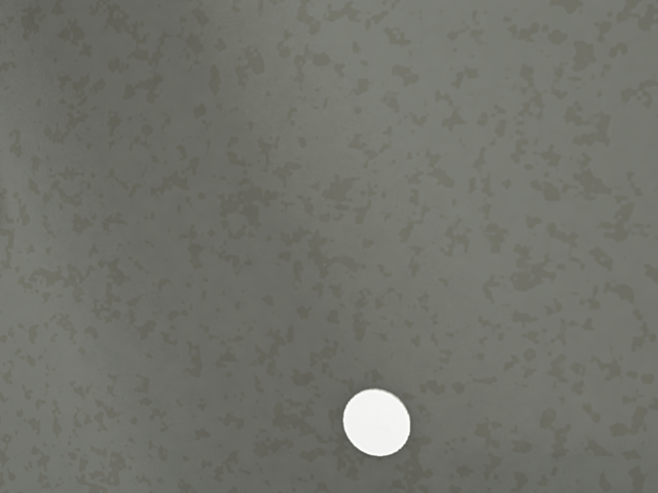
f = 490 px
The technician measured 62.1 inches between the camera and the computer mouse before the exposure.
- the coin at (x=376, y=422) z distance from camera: 6.2 inches
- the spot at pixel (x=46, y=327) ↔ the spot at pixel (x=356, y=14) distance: 6.3 inches
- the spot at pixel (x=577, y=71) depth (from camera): 5.5 inches
